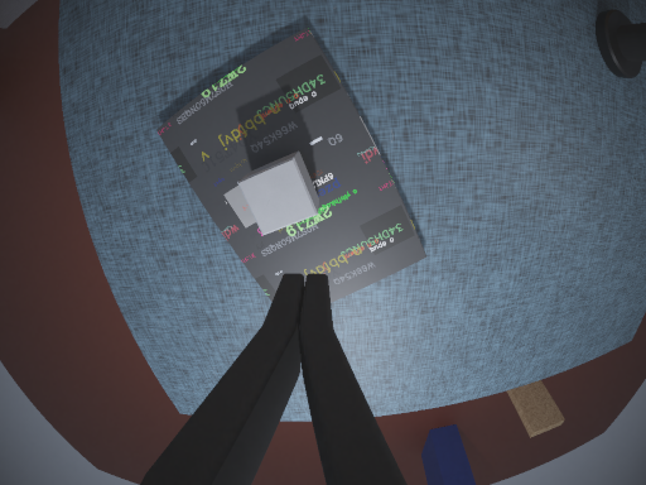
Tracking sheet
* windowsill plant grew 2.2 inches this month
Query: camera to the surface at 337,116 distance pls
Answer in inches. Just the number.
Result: 9
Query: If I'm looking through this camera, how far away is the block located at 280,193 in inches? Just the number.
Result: 8.3
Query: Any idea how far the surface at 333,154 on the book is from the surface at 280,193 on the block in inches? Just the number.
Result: 2.5
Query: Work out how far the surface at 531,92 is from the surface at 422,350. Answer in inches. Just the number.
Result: 12.8
